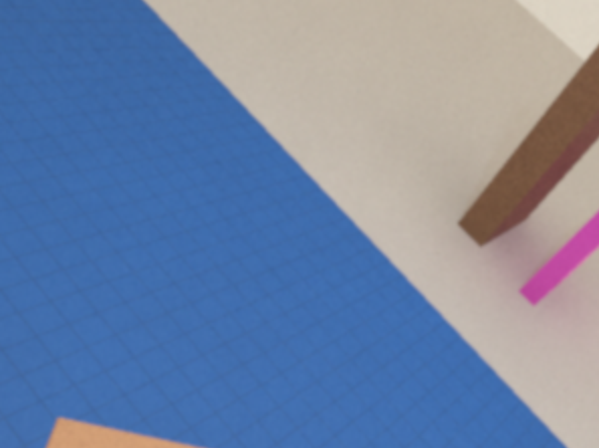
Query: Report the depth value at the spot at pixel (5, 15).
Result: 55.4 centimetres
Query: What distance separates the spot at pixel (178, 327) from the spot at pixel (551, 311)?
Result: 179.9 centimetres
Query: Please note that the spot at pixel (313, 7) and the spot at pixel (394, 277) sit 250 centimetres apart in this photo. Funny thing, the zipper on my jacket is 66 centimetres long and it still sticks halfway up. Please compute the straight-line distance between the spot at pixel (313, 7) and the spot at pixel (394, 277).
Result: 250 centimetres
